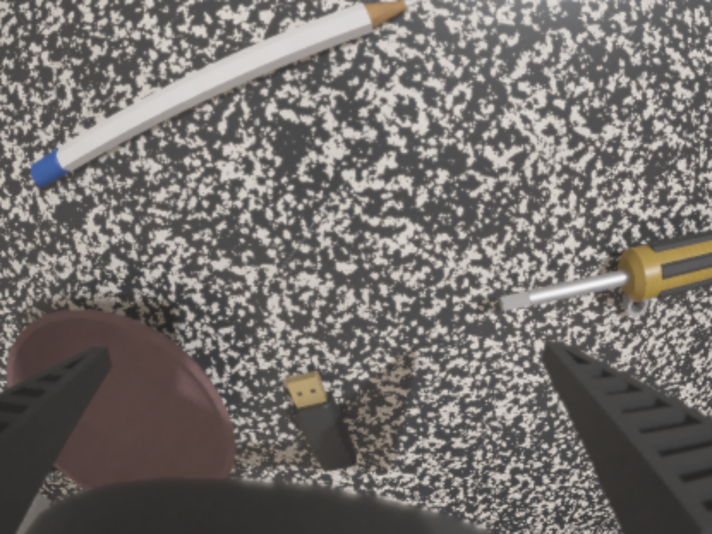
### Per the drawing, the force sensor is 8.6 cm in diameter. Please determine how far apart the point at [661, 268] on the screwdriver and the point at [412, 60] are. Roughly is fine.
approx. 11 cm

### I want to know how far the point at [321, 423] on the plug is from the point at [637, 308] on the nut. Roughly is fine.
approx. 13 cm

